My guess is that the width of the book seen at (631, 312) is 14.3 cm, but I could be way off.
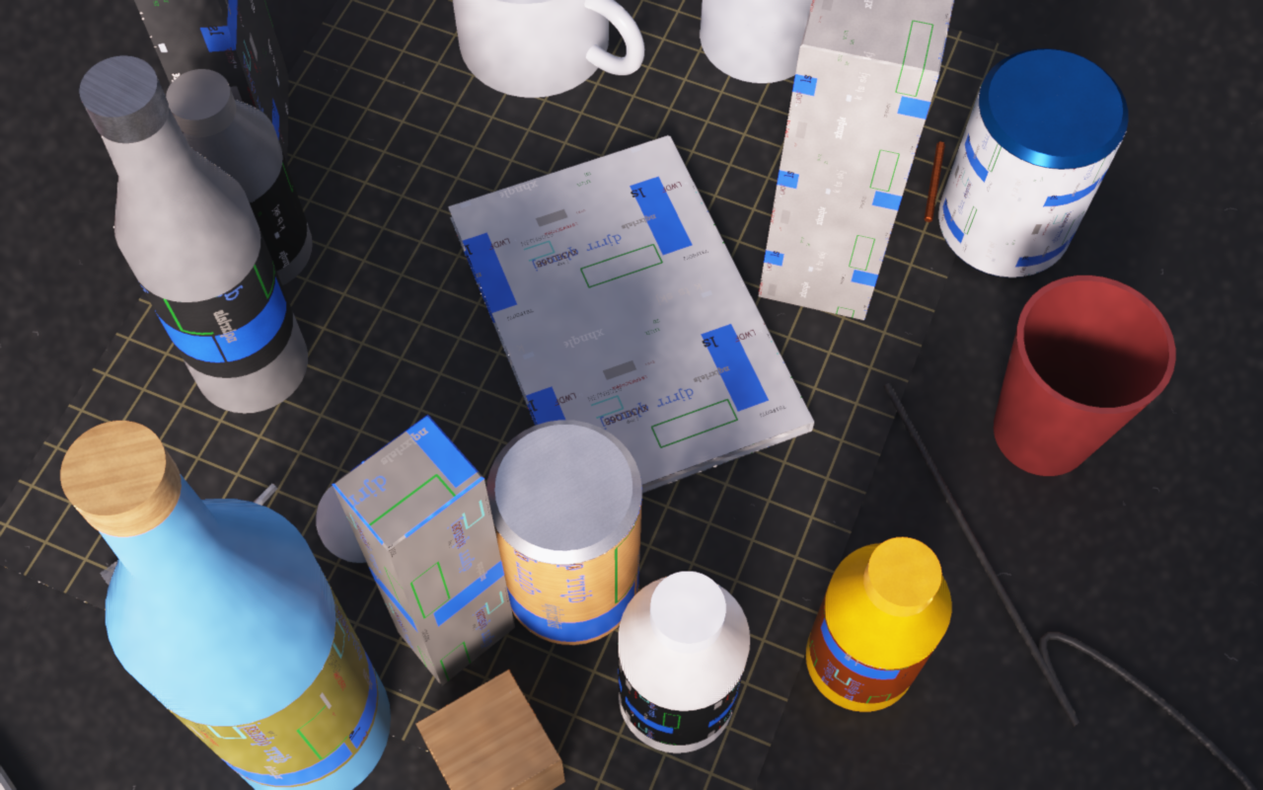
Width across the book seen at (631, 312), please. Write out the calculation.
Depth ≈ 77.7 cm
Endpoints: (511, 367), (739, 273)
Size in the image = sqrt((739 - 511)^2 + (367 - 273)^2) = 247 px
Focal length ≈ 1460 px
Physical size = depth * size in the image / focal length = 77.7 * 247 / 1460 = 13.1 cm
